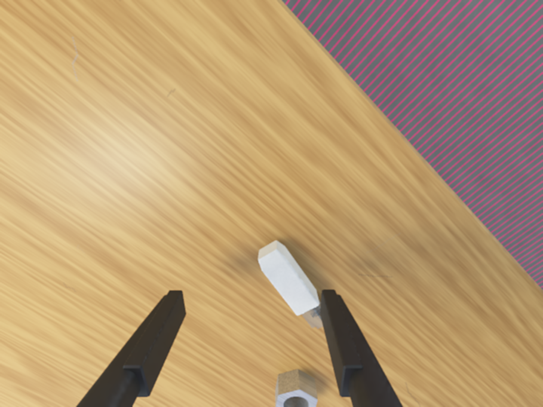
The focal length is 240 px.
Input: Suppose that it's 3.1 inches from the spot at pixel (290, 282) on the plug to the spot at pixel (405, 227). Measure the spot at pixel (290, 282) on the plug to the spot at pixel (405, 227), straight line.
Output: 3.1 inches
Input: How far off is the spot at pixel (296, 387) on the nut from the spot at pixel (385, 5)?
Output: 47.6 inches
